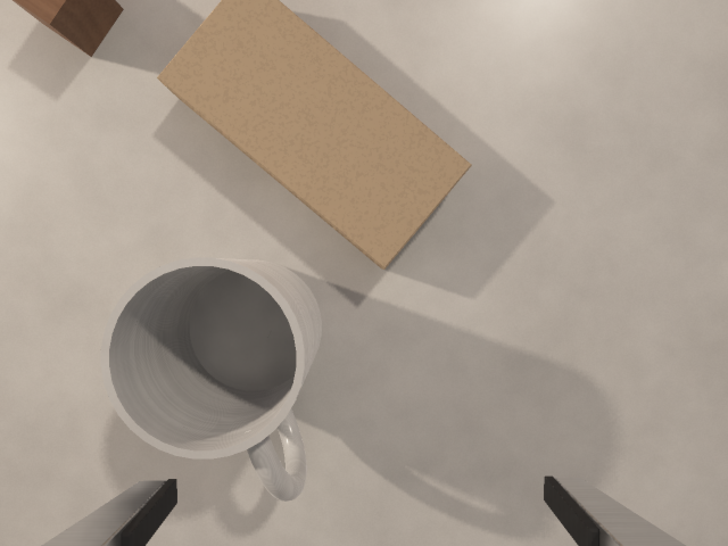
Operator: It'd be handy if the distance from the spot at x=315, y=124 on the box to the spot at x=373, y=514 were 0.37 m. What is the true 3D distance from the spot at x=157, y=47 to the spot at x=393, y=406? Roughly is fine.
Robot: ~0.23 m
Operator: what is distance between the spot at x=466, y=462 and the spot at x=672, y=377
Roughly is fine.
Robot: Close to 0.12 m.
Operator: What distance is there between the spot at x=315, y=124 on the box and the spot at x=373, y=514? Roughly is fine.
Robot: It comes to 0.21 m.
